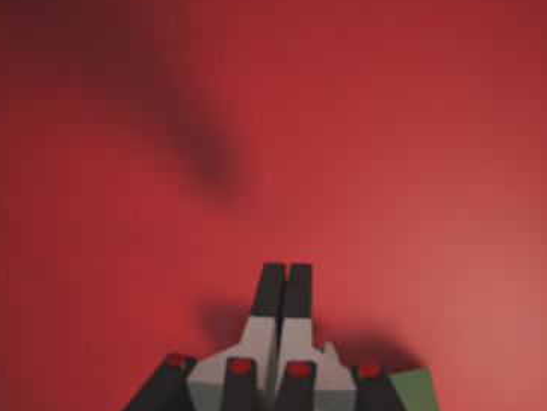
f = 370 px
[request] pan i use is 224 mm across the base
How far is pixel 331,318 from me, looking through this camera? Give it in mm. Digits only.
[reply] 172
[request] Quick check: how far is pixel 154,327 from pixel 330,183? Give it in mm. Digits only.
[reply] 127
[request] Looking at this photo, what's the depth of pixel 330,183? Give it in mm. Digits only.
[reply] 153
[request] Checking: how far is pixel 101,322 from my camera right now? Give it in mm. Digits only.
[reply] 203
